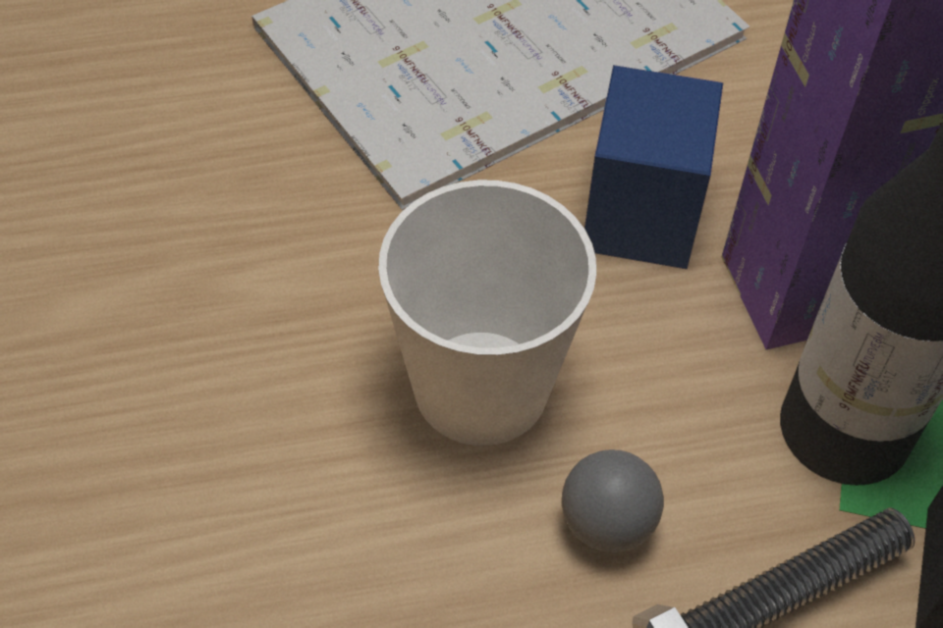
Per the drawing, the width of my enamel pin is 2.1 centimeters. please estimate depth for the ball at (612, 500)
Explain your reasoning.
Actual size ≈ 4.2 cm
Opposite edges: (576, 464), (649, 537)
Apparent size = √((649 − 576)² + (537 − 464)²) = 103 px
Focal length ≈ 1380 px
Distance = focal length × actual size / apparent size = 1380 × 4.2 / 103 = 56.3 cm
